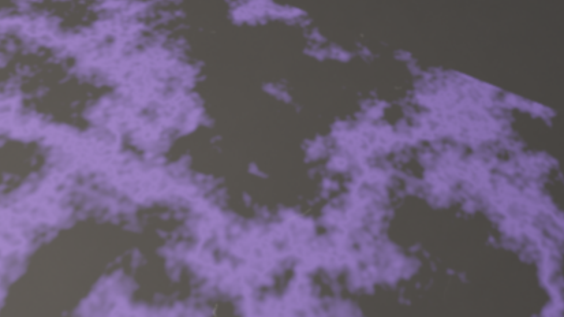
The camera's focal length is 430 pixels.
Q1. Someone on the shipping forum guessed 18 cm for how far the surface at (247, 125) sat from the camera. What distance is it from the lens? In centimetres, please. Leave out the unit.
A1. 24.1

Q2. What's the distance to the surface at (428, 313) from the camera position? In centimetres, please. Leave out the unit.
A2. 19.1

